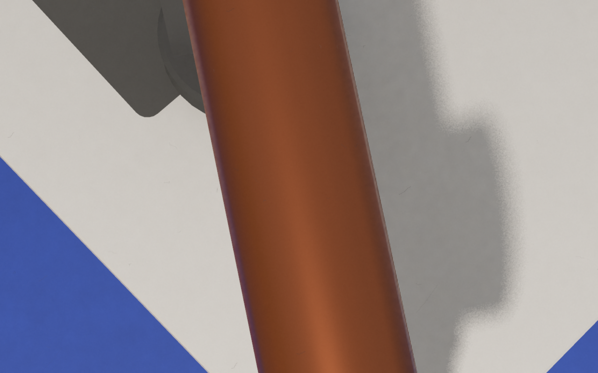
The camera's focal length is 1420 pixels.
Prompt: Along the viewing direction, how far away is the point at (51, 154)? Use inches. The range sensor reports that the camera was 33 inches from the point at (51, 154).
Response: 33 inches

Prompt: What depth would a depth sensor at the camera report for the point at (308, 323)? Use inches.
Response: 20.4 inches

